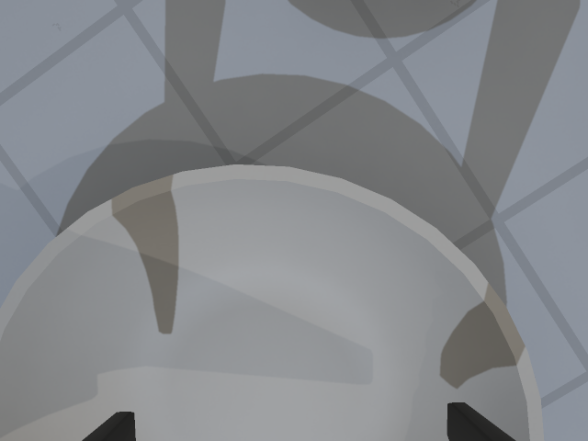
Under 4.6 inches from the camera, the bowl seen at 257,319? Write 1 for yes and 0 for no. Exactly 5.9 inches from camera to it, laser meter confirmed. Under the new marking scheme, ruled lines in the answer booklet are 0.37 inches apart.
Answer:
0
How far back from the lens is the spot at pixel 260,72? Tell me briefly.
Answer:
5.8 inches.
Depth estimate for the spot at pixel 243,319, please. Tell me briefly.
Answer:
5.9 inches from the camera.
